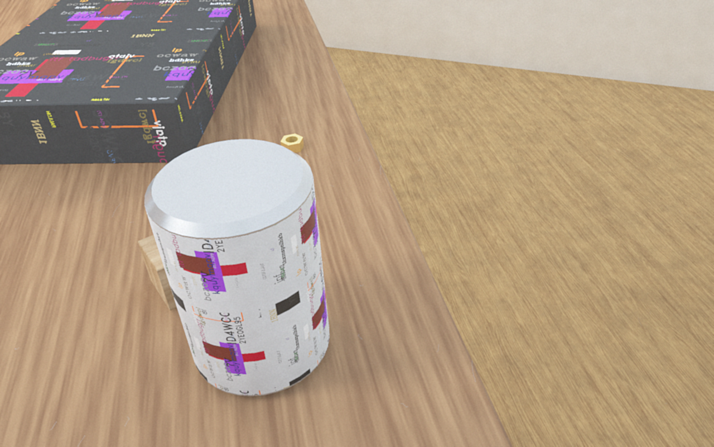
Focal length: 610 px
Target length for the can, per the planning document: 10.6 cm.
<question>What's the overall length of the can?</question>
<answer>Estimated 12.5 cm.</answer>
